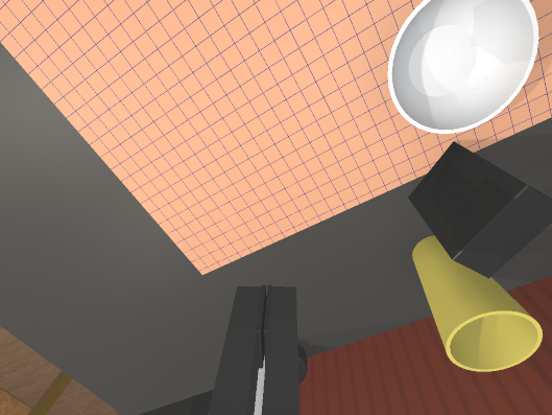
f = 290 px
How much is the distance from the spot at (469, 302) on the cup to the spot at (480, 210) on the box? 73 mm
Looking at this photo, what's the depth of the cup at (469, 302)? 213 mm
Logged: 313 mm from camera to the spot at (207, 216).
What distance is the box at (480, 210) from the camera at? 189 mm
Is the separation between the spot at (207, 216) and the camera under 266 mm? no
